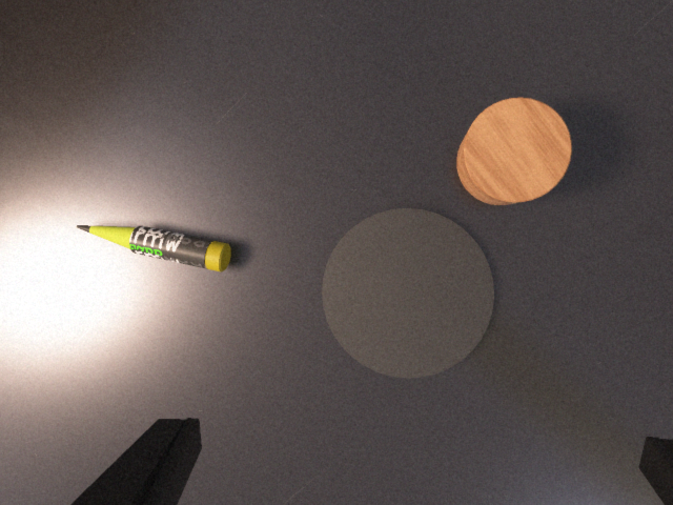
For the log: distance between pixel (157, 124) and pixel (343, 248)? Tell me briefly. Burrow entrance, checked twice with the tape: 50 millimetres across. 144 millimetres or so.
